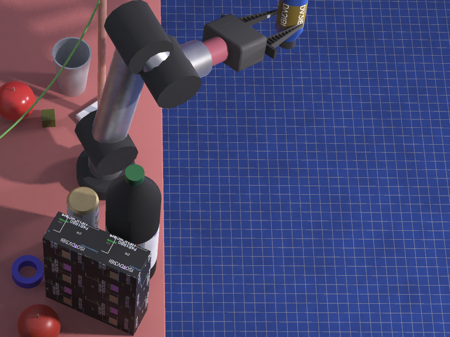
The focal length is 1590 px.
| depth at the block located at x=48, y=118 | 2.83 meters. |
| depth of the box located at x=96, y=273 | 2.51 meters. |
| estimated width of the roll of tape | 0.05 meters. |
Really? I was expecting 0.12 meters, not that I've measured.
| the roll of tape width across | 0.05 meters. |
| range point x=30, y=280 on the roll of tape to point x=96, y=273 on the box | 0.2 meters. |
